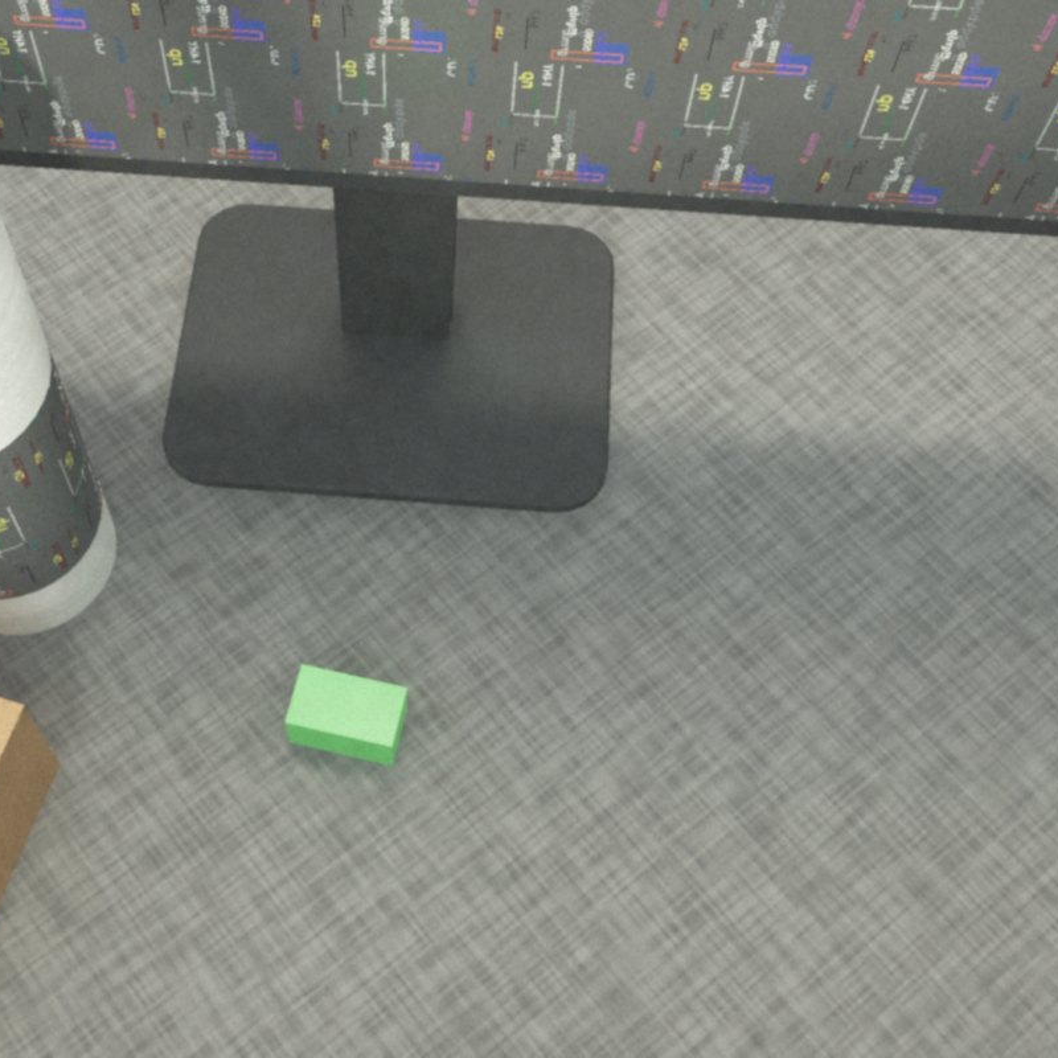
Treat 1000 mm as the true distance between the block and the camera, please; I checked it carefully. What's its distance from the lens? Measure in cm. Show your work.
Depth = 100.0 cm, as given
Answer: 100.0 cm
